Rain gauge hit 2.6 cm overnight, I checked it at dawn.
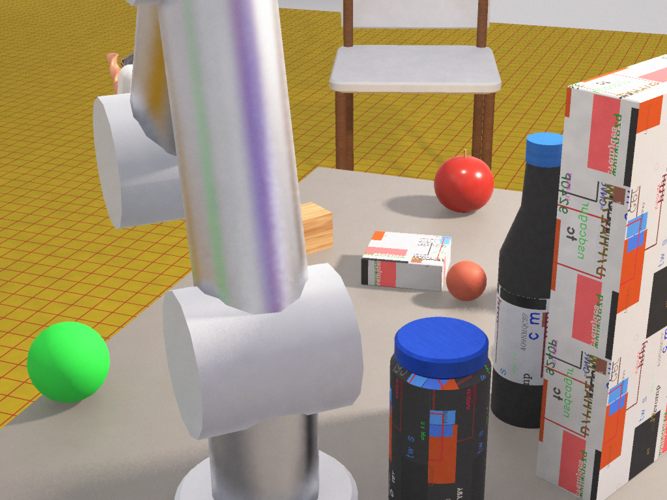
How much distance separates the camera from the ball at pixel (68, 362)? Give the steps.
True size: about 6.5 cm
Opposite edges: (31, 380), (105, 343)
Apparent size = sqrt((105 - 31)^2 + (380 - 343)^2) = 83 px
Focal length: about 1070 px
Depth = focal length * true size / apparent size = 1070 * 6.5 / 83 = 83.8 cm
